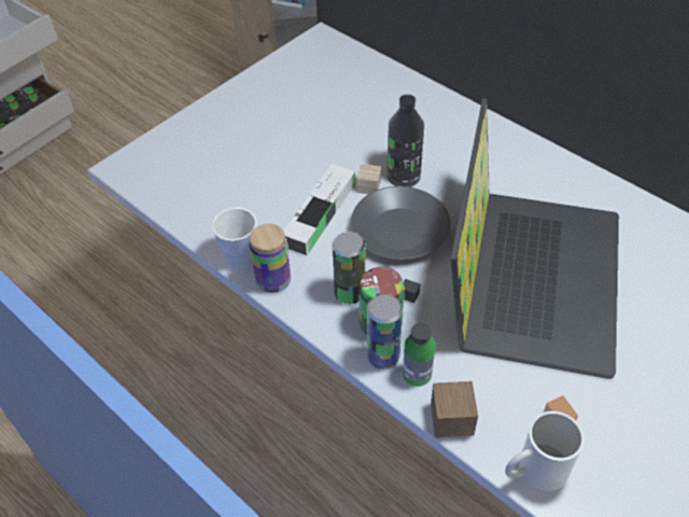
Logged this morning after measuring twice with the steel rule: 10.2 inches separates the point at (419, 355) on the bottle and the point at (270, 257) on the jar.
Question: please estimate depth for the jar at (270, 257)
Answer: 44.7 inches.

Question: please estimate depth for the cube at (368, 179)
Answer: 51.4 inches.

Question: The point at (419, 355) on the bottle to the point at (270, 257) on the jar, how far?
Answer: 10.2 inches.

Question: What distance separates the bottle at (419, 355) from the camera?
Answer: 40.8 inches.

